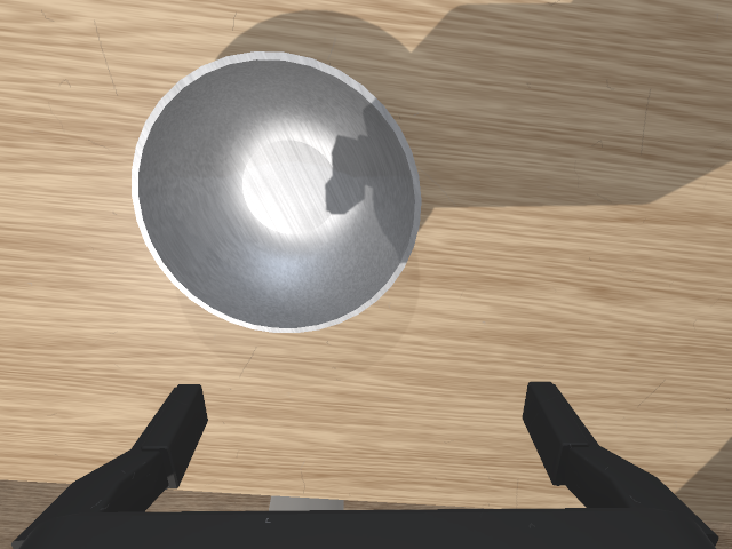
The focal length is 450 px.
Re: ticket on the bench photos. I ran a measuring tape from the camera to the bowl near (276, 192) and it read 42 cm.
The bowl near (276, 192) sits 42 cm from the camera.
